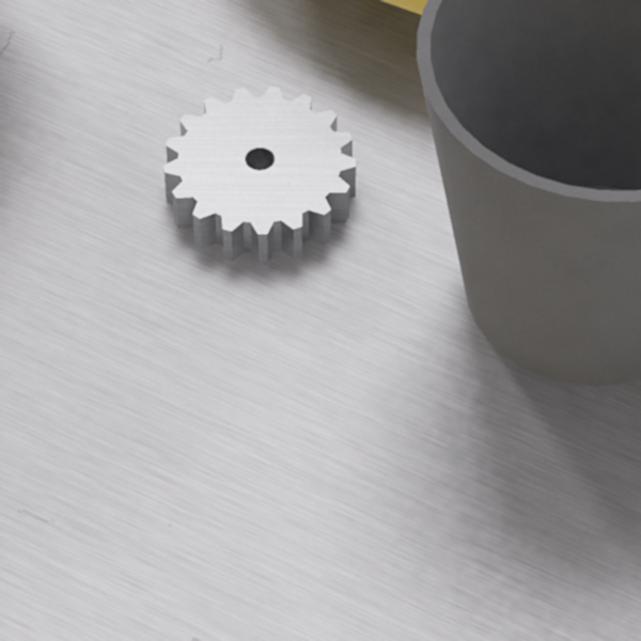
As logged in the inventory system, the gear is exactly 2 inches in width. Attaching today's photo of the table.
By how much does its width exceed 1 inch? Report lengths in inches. That comes to 1 inch.
